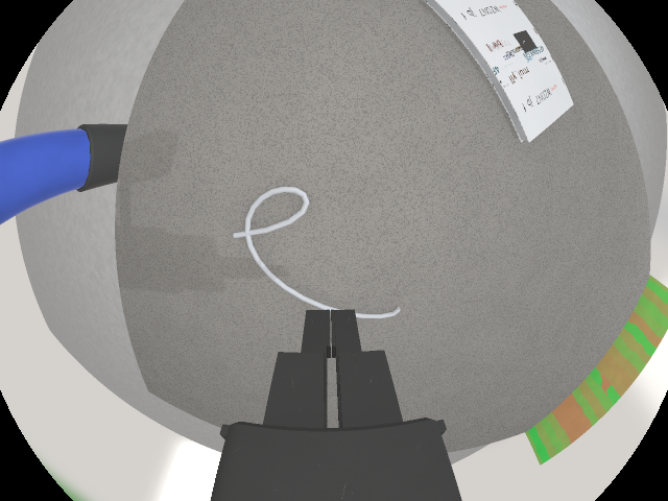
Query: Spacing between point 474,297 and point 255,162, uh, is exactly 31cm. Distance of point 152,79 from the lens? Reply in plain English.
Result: That's 14.9cm.
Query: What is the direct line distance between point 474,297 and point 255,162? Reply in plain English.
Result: 31cm
